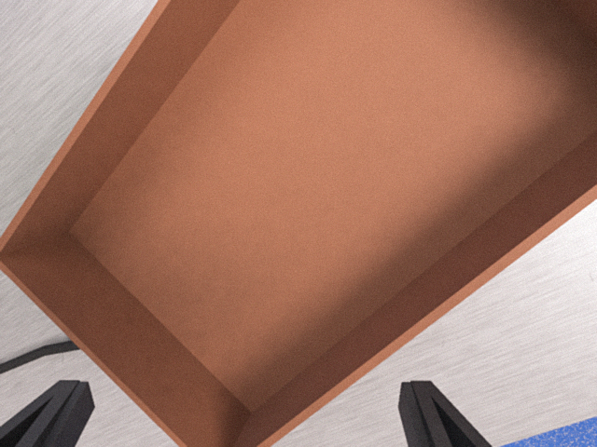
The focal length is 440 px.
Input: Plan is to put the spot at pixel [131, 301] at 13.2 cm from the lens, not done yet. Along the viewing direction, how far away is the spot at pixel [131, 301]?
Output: 23.3 cm.
